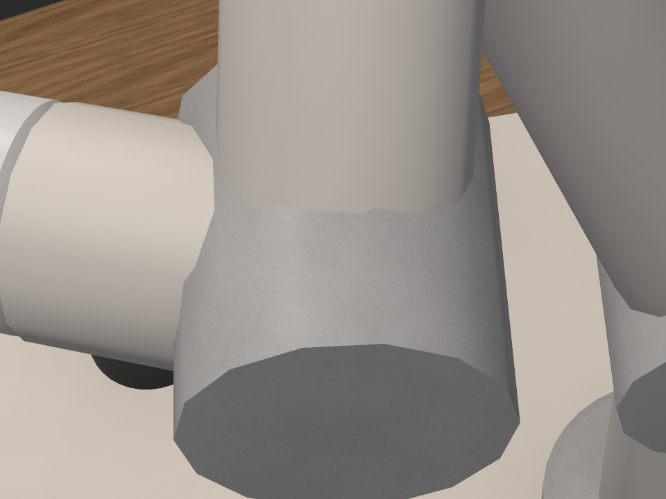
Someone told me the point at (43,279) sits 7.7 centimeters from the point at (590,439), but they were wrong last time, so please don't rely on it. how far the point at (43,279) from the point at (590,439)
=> roughly 36.6 centimeters
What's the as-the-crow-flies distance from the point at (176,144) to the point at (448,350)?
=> roughly 8.2 centimeters
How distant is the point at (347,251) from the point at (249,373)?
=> roughly 3.2 centimeters
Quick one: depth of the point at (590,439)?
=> roughly 79.5 centimeters
